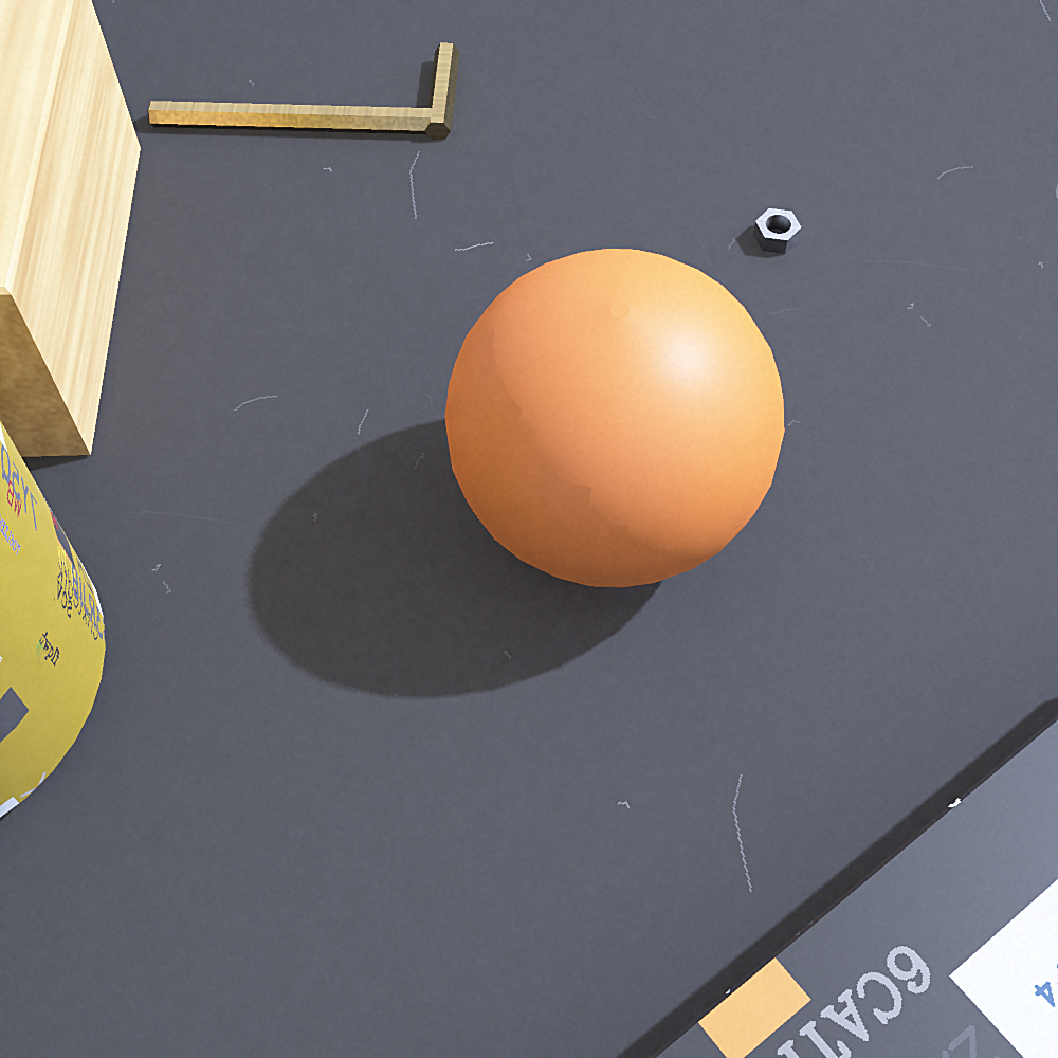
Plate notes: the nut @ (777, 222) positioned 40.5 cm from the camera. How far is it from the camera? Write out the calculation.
Depth = 40.5 cm (given)
No estimate is needed, so the answer is 40.5 cm.
